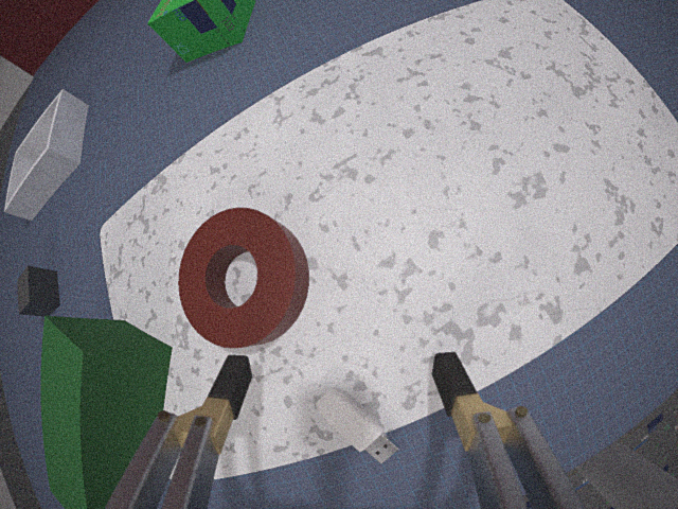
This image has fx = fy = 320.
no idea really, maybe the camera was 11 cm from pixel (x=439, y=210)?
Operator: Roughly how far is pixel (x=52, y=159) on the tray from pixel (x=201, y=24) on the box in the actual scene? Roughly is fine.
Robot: 21 cm
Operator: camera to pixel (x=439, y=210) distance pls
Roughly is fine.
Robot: 15 cm
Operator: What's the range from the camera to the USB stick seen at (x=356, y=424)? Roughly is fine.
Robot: 13 cm
